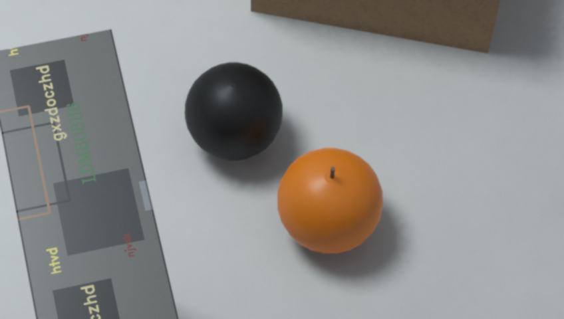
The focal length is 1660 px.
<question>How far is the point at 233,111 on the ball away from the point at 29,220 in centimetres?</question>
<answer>Close to 30.2 centimeters.</answer>
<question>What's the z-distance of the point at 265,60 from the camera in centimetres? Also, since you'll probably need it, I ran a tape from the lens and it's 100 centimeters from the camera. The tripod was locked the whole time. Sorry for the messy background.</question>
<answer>That's 100 centimeters.</answer>
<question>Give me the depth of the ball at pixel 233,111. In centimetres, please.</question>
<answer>92.1 centimeters.</answer>
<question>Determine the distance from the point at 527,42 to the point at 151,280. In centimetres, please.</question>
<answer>43.7 centimeters</answer>
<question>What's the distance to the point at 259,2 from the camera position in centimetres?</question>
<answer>100.6 centimeters from the camera.</answer>
